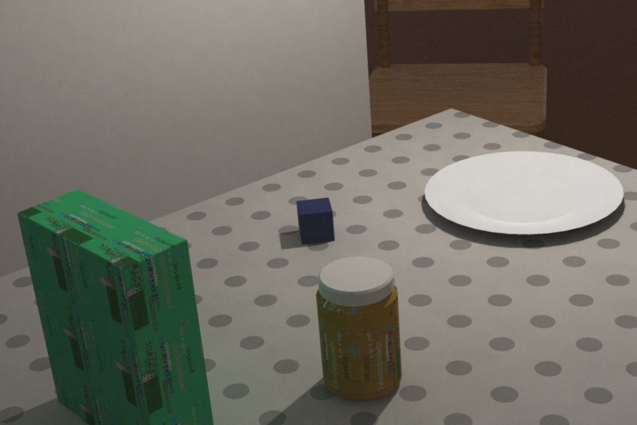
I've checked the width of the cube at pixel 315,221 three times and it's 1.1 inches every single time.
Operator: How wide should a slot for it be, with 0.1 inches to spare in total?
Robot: 1.2 inches.
